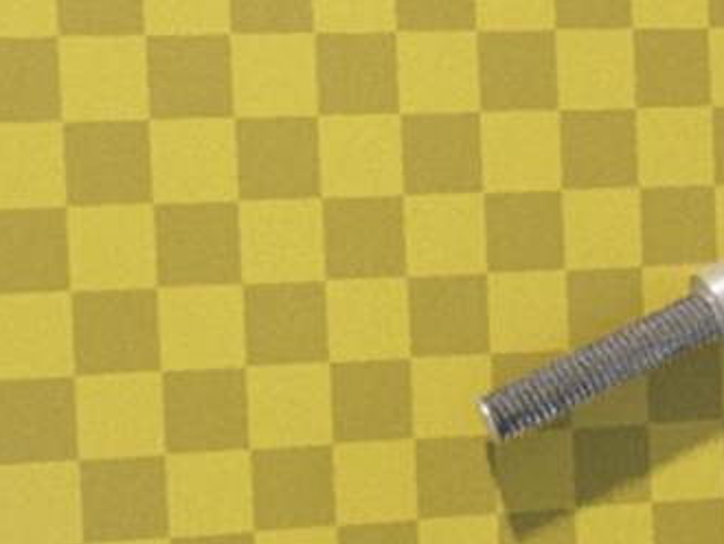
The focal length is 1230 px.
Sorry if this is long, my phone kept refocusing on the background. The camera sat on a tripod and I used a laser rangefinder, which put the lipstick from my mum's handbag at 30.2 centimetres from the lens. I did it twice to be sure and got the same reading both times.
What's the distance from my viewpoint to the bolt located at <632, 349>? approx. 17.5 centimetres
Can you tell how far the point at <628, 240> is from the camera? approx. 18.5 centimetres
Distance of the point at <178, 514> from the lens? approx. 18 centimetres
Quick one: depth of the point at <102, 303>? approx. 17.9 centimetres
